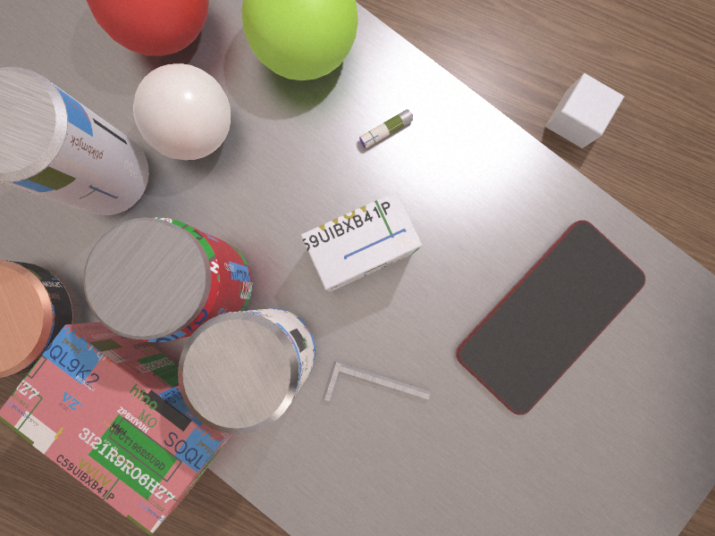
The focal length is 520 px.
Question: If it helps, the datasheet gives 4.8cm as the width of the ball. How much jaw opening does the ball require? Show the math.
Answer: True size = 4.8 cm, as given
So the width is 4.8 cm.
